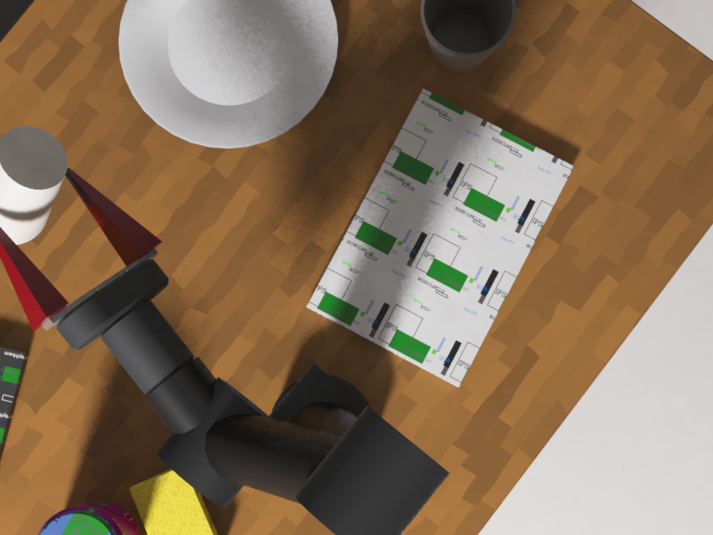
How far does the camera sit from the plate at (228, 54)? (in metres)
1.38 meters.
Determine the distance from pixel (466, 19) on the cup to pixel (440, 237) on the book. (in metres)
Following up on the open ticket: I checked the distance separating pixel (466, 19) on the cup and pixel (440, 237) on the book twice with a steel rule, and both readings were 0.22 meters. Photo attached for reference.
The stated value is 0.22 meters.
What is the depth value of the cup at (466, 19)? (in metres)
It's 1.38 meters away.
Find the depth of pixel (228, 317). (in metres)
The depth is 1.35 meters.
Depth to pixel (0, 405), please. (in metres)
1.33 meters.
